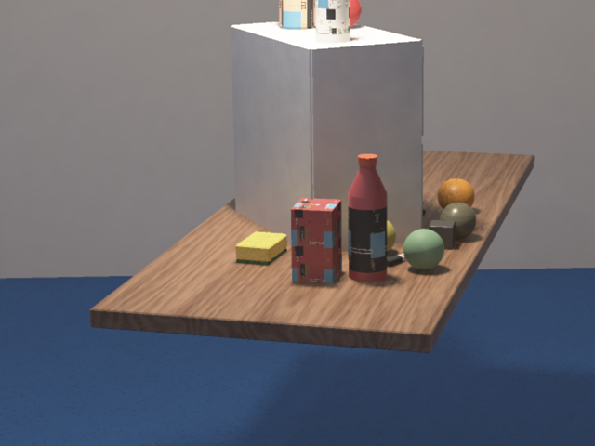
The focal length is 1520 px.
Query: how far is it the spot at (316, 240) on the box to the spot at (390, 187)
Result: about 0.26 m
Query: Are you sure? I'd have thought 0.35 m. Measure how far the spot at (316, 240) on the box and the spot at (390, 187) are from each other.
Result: about 0.26 m
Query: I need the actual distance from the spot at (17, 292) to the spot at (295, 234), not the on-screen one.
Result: about 2.73 m
